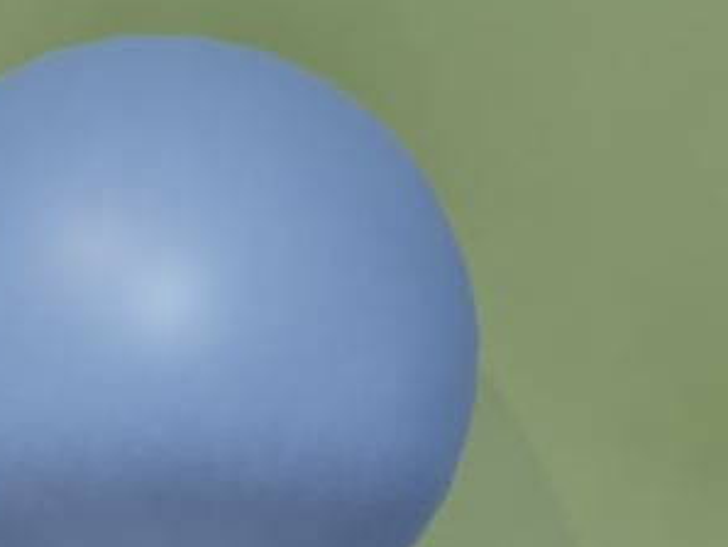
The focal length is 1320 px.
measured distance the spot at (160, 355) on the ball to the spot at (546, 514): 61 mm
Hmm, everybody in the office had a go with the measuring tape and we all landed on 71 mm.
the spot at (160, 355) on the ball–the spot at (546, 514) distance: 71 mm
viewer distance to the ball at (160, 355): 79 mm
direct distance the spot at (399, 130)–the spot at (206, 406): 51 mm
